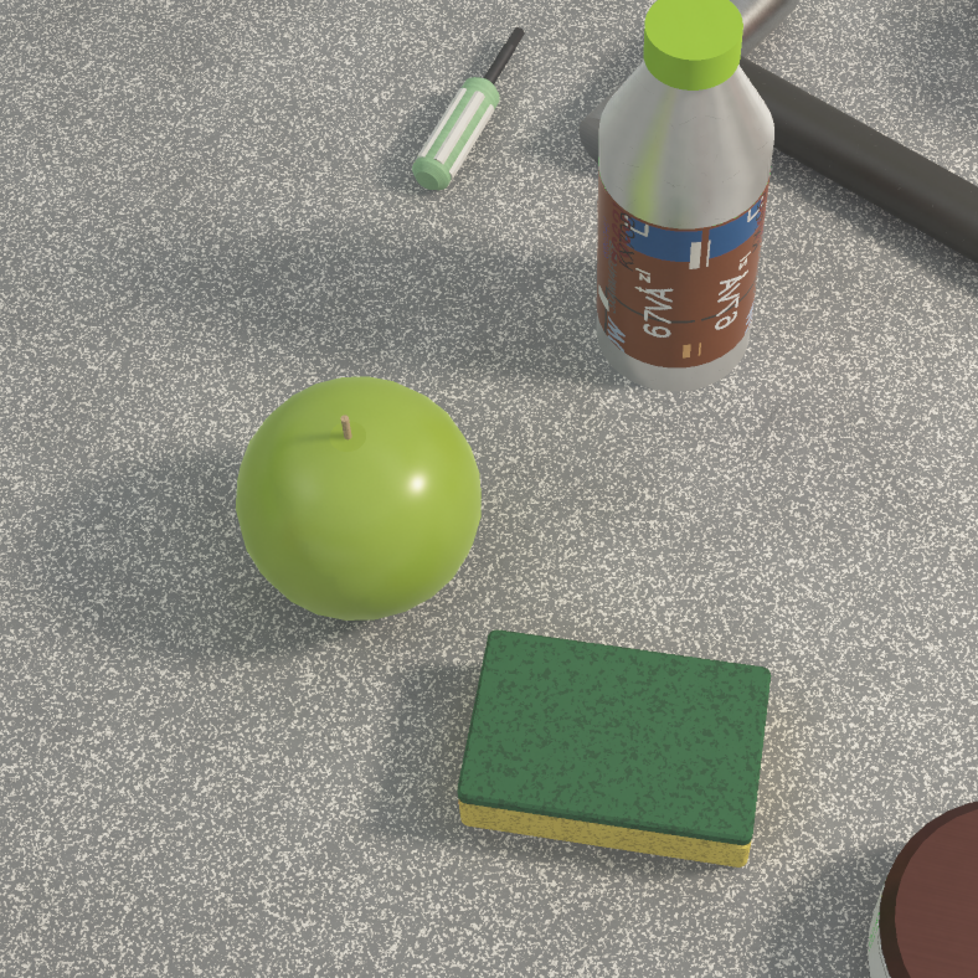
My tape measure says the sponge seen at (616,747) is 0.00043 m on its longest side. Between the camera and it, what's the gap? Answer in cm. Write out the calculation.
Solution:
0.00043 m can't be right, so I'll go by the picture.
Physical size ≈ 9.1 cm
Edge pixels: (469, 726), (759, 768)
Size in the image = √((759 - 469)² + (768 - 726)²) = 293 px
Focal length ≈ 1950 px
Distance from the camera = focal length · physical size / size in the image = 1950 · 9.1 / 293 = 60.6 cm
